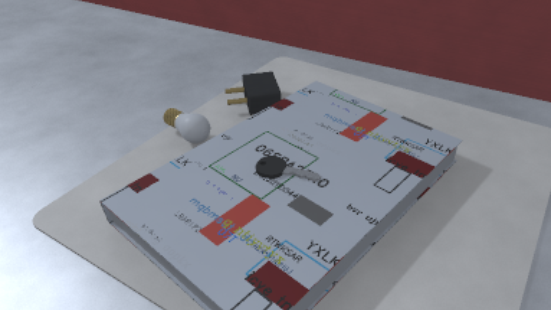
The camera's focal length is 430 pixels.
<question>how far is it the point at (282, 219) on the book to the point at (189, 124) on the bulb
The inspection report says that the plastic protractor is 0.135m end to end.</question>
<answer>Around 0.119m.</answer>
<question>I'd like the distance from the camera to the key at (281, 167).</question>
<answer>It's about 0.269m away.</answer>
